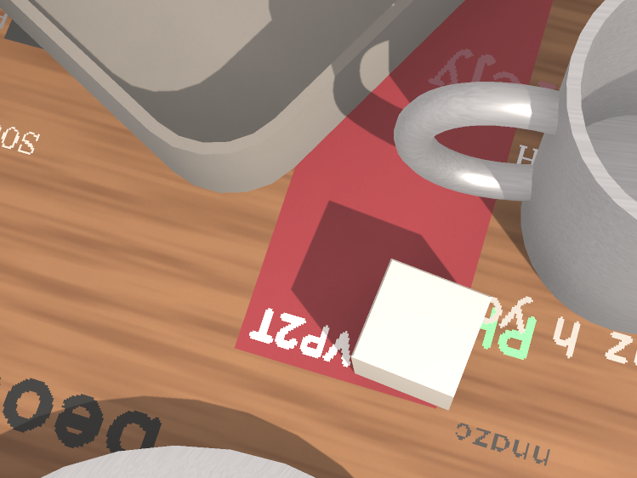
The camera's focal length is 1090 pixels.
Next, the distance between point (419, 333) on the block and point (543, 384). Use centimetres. I'd say 4.5cm.
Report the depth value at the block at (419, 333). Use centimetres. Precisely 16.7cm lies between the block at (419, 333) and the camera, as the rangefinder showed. No need to estimate: it's 16.7cm.
